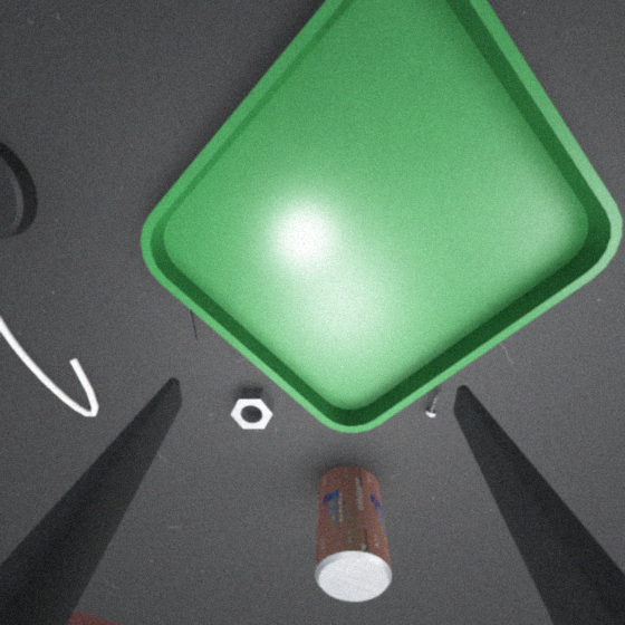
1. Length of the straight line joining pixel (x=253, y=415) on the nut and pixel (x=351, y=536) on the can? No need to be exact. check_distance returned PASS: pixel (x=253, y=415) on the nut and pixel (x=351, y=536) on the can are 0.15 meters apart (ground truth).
0.15 meters.
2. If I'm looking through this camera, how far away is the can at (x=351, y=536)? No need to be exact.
About 0.34 meters.
